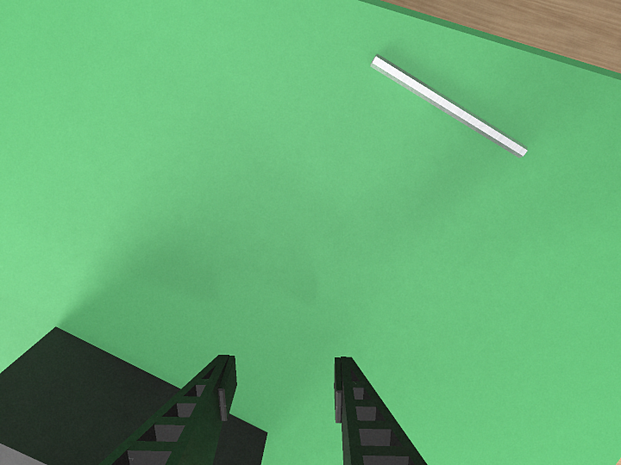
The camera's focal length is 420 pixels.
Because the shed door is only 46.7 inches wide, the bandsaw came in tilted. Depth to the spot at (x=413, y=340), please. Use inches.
5.9

